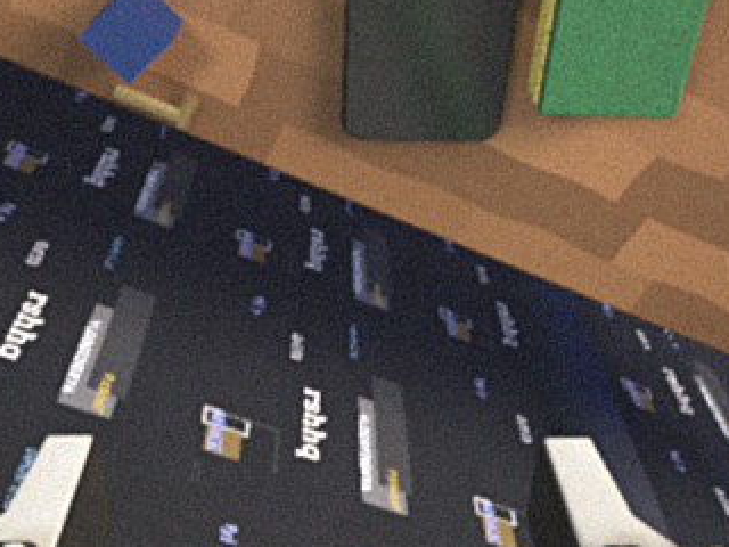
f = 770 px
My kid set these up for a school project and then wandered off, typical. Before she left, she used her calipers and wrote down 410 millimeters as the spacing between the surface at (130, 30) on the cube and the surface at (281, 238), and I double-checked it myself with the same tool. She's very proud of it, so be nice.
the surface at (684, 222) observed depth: 382 millimeters
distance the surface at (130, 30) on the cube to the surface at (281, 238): 410 millimeters
